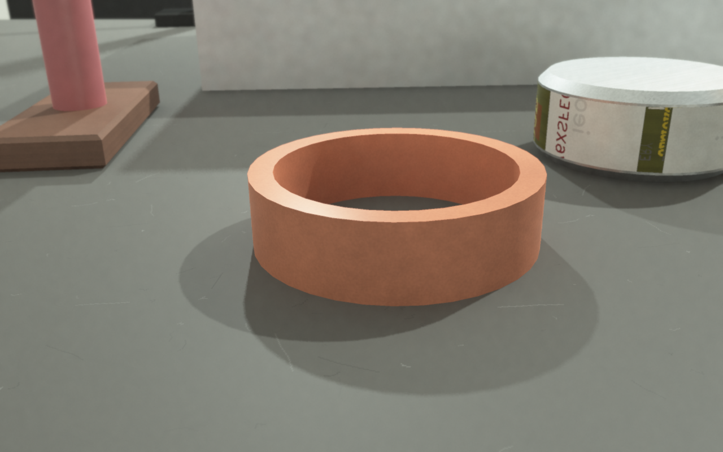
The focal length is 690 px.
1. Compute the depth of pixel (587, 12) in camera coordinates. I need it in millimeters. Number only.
423
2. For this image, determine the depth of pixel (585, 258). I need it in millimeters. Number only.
208
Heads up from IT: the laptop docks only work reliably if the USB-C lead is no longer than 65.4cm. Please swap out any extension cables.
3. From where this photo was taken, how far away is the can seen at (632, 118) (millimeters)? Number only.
256
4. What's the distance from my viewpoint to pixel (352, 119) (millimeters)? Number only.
368
